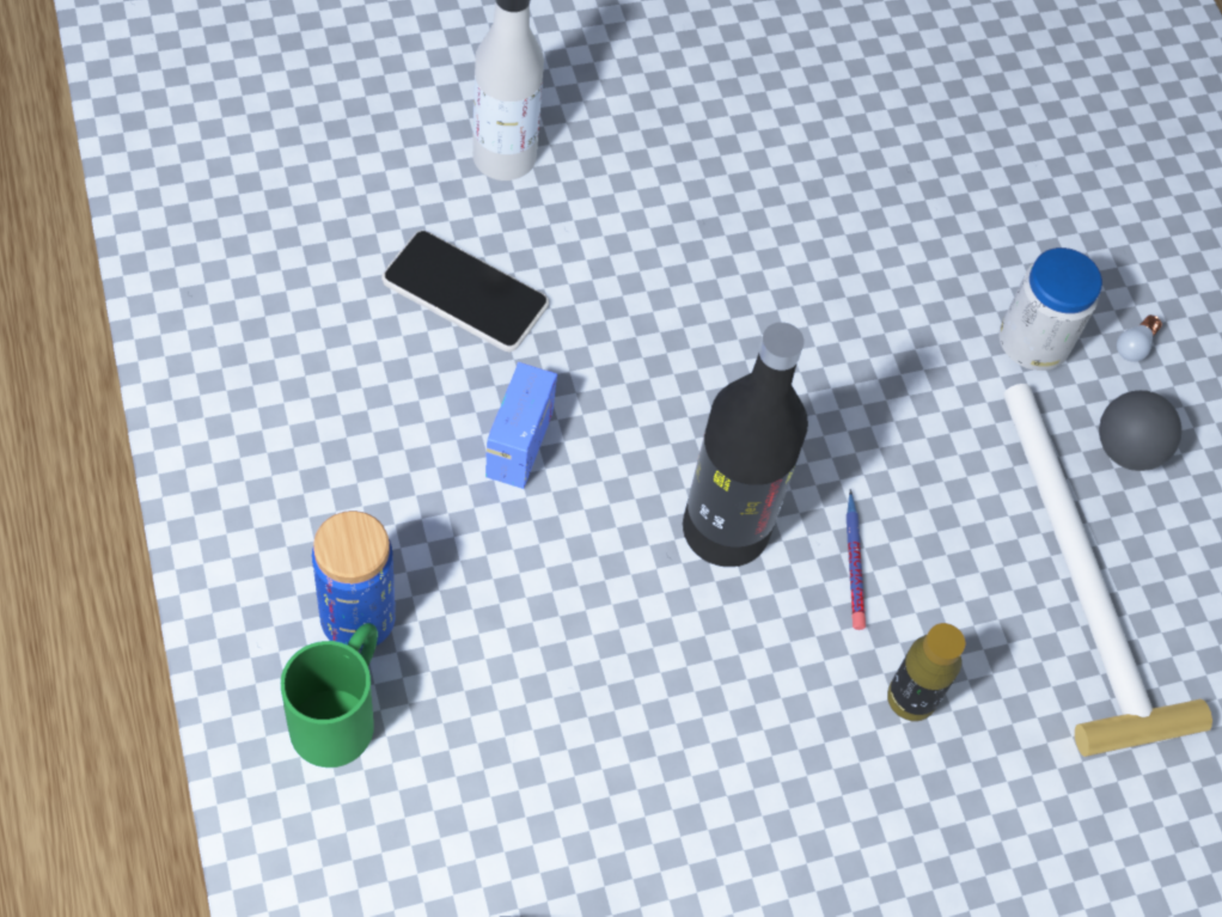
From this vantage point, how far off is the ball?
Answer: About 1.61 meters from the camera.
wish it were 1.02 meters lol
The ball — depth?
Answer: I'd say 1.61 meters.
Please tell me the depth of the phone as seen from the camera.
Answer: 1.67 meters from the camera.
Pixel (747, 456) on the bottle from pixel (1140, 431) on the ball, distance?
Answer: 0.4 meters
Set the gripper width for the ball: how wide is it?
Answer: It's about 0.07 meters across.
